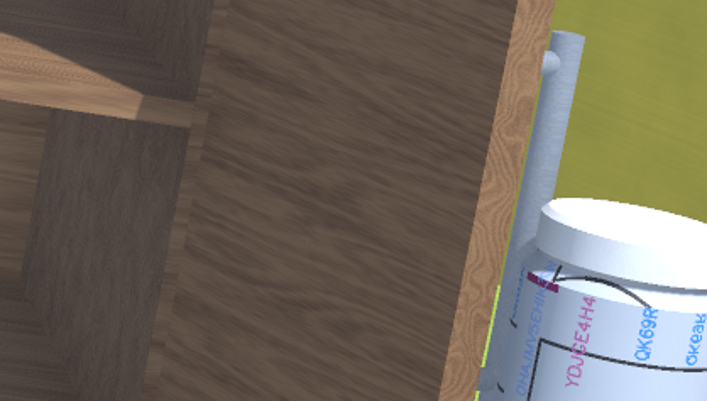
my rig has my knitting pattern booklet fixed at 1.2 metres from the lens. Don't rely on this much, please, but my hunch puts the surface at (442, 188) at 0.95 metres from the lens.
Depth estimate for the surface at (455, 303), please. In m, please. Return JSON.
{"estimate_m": 1.27}
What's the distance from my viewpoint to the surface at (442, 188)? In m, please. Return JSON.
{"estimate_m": 1.27}
